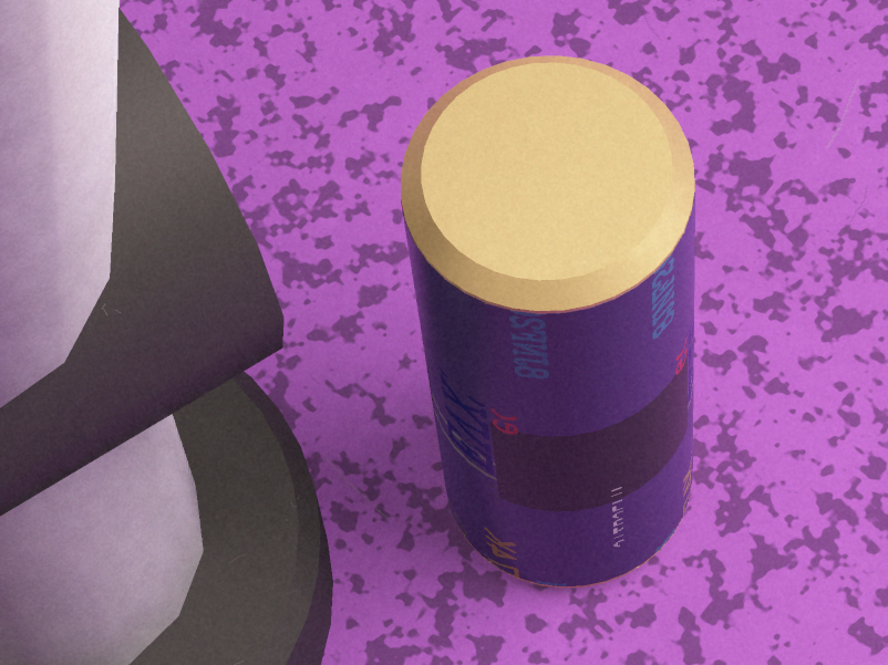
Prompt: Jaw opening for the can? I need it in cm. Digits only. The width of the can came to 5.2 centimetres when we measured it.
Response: 5.2

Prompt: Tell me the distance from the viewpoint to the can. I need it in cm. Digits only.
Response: 57

